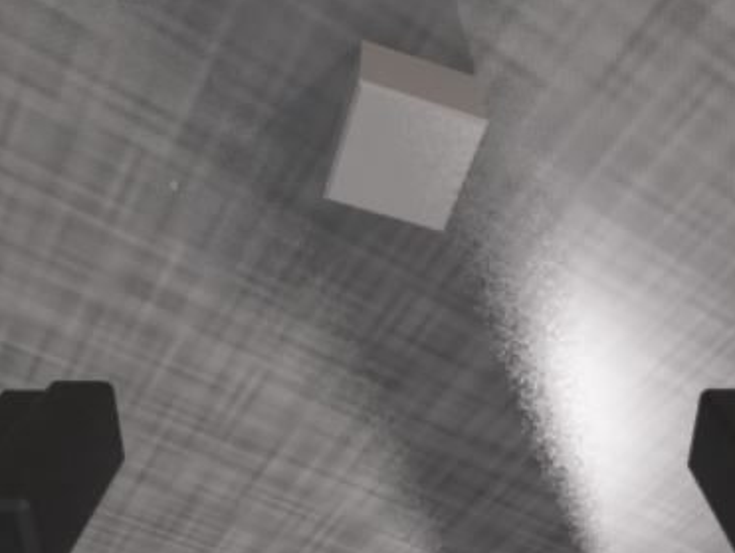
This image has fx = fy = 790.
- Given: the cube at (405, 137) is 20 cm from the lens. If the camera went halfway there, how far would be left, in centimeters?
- Going by the figure you gave, it's 10 cm.
